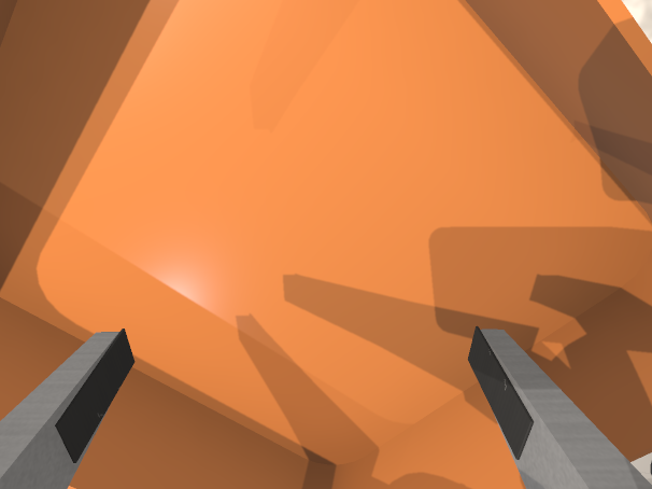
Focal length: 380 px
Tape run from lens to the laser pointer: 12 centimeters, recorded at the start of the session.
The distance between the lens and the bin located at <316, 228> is 15.3 centimeters.
